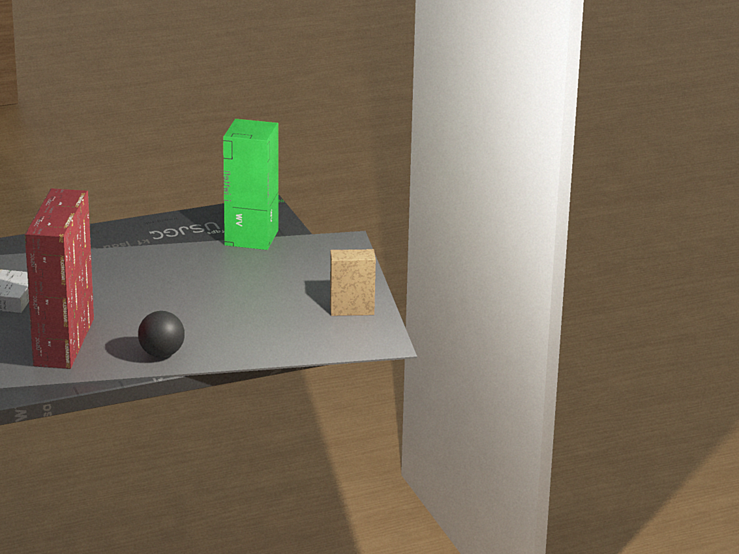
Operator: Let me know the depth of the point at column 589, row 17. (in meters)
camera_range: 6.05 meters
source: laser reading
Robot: 6.05 meters
